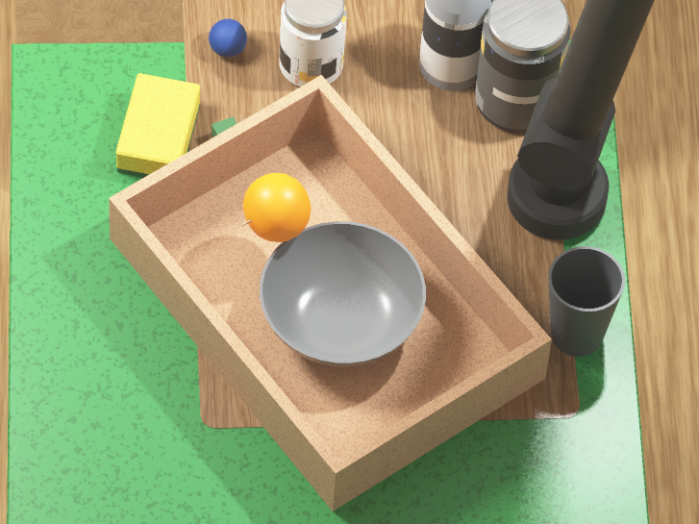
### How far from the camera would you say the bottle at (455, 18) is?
4.02m

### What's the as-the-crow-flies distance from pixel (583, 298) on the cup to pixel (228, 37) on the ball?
0.47m

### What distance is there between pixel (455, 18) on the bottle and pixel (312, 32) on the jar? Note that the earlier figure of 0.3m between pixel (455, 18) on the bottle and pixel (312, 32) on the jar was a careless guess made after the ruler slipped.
0.14m

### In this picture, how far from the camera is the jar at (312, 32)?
4.04m

